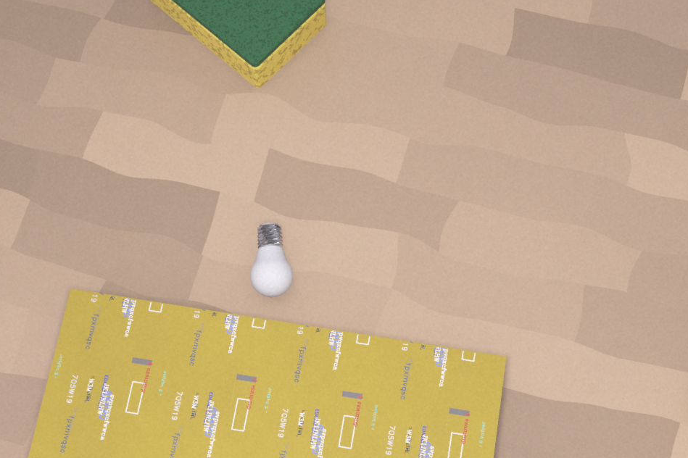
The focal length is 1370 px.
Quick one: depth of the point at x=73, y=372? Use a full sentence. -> The point at x=73, y=372 has a depth from the camera of 713mm.
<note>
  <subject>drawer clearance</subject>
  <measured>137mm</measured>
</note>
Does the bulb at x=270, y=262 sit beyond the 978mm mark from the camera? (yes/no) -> No.
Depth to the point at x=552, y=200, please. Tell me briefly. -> The depth at the point at x=552, y=200 is 774mm.
